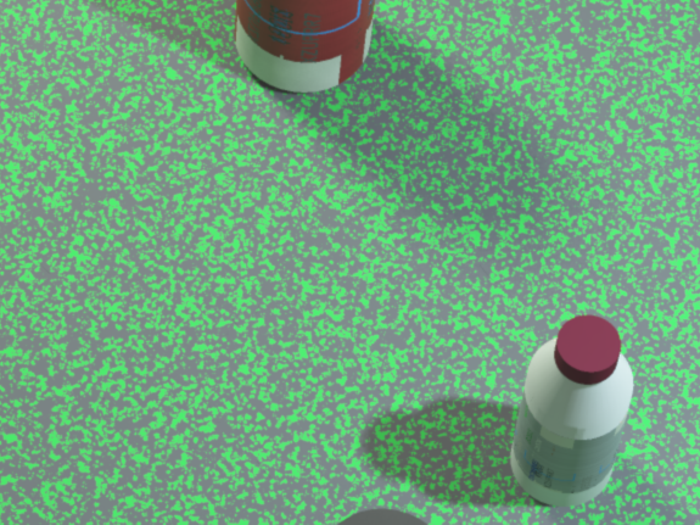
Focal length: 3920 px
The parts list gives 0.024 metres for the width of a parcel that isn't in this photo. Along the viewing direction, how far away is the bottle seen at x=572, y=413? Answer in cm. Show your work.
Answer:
Actual size ≈ 4.9 cm
Edge pixels: (522, 397), (624, 423)
Size in pixels = √((624 - 522)² + (423 - 397)²) = 105 px
Distance = focal length × actual size / size in pixels = 3920 × 4.9 / 105 = 182.9 cm
